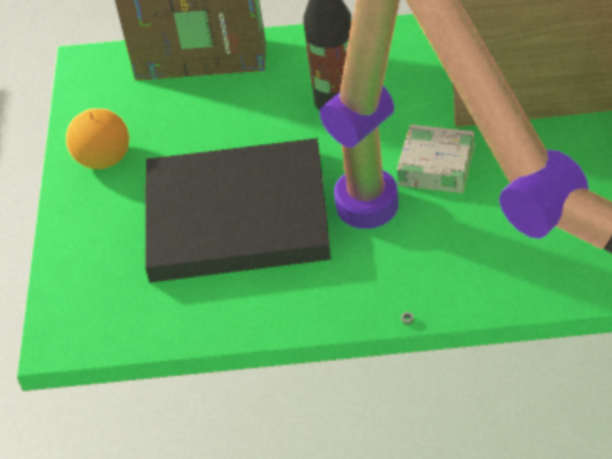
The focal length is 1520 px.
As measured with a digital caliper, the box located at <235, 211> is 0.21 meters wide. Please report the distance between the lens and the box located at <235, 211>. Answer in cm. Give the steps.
Actual span = 21.0 cm (your figure)
Opposite edges: (146, 220), (325, 199)
Span in the image = √((325 - 146)² + (220 - 199)²) = 180 px
Distance = focal length · actual span / span in the image = 1520 · 21.0 / 180 = 177.3 cm
